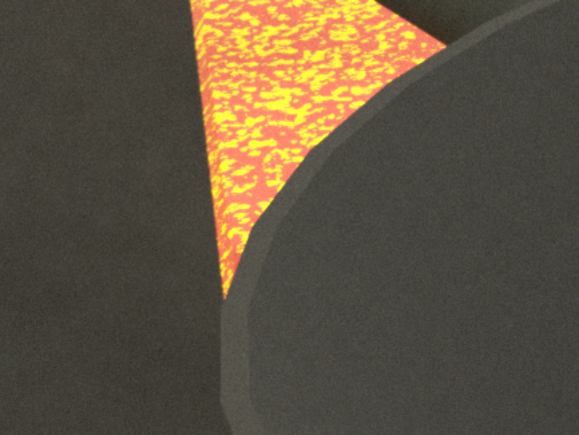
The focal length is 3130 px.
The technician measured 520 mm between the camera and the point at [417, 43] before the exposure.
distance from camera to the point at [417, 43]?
520 mm

